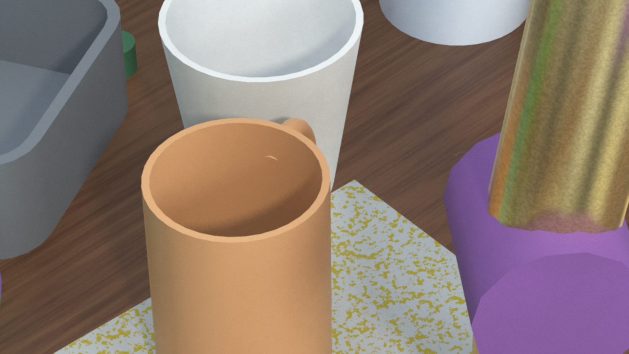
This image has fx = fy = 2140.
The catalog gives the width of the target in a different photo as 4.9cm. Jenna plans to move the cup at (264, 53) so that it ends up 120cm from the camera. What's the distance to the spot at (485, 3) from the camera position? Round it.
103cm.
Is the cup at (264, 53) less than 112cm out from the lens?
Yep.
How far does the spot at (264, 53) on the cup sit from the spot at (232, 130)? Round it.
13cm.
